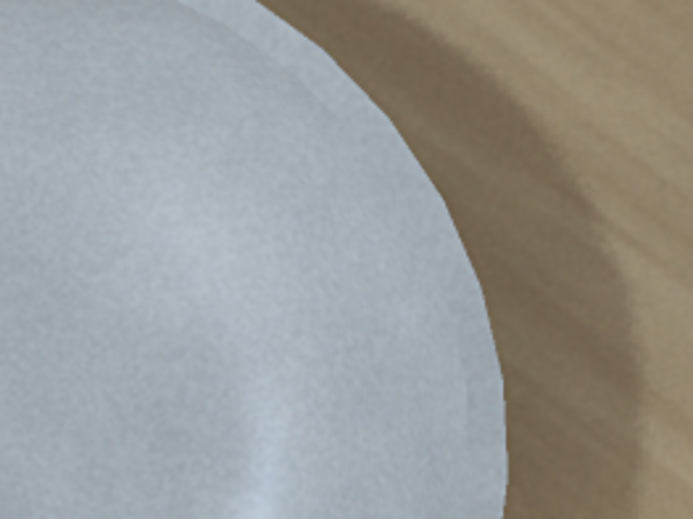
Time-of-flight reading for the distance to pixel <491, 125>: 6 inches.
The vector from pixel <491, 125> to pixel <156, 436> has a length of 2 inches.
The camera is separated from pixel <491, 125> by 6 inches.
